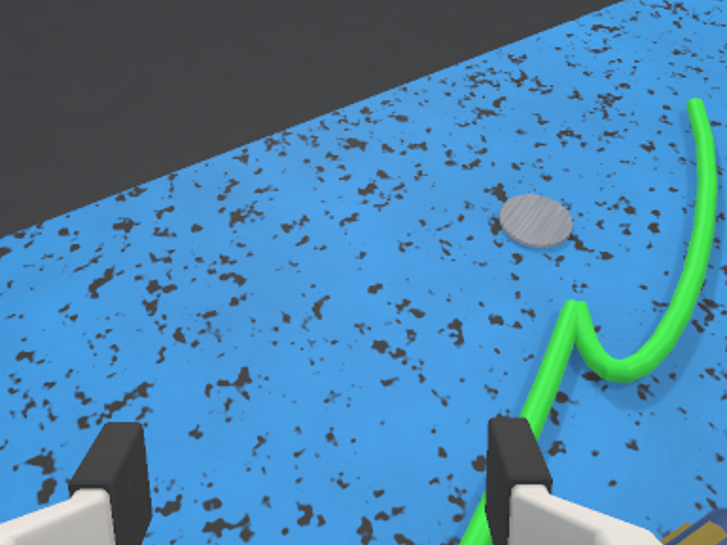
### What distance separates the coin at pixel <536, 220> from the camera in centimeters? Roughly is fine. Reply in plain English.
I'd say 25 centimeters.

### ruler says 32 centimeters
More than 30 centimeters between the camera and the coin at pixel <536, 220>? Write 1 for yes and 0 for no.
1

